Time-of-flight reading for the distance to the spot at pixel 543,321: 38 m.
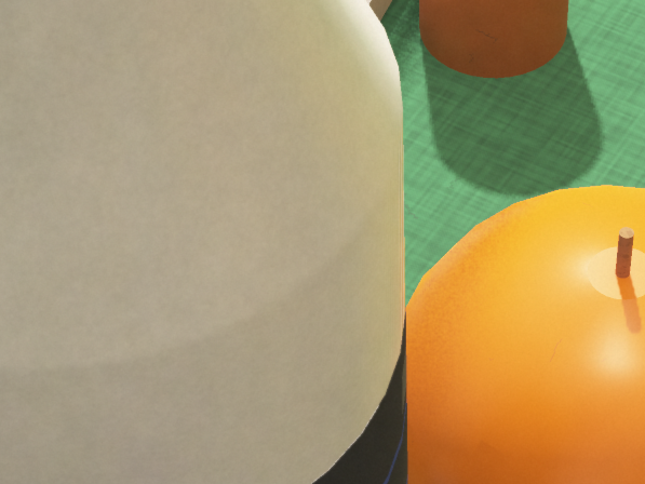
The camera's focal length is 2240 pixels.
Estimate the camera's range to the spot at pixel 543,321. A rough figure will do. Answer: It looks closer to 38 cm, so I'd double-check that 38 m.
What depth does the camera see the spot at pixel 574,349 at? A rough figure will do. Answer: roughly 37 cm
